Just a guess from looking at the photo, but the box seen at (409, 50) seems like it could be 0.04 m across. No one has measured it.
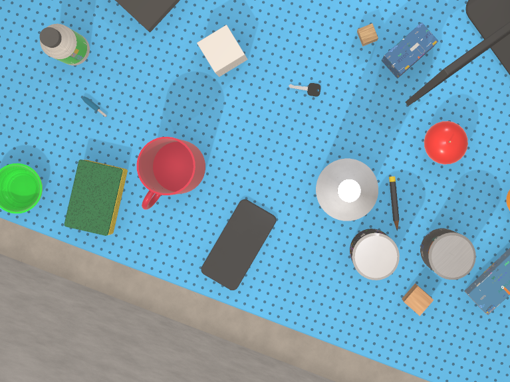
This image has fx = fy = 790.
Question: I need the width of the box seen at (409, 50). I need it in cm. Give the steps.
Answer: Depth ≈ 128.6 cm
Opposite edges: (400, 40), (418, 59)
Size in the image = sqrt((418 - 400)^2 + (59 - 40)^2) = 26 px
Actual size = depth * size in the image / focal length = 128.6 * 26 / 790 = 4.2 cm
